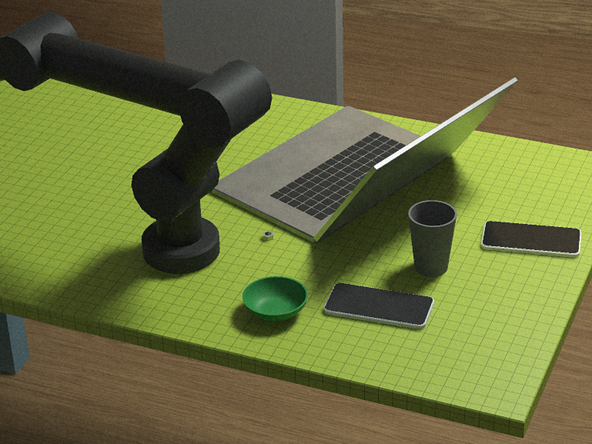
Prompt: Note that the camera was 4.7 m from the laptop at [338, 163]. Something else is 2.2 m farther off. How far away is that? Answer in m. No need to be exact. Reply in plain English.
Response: It works out to 6.9 m.

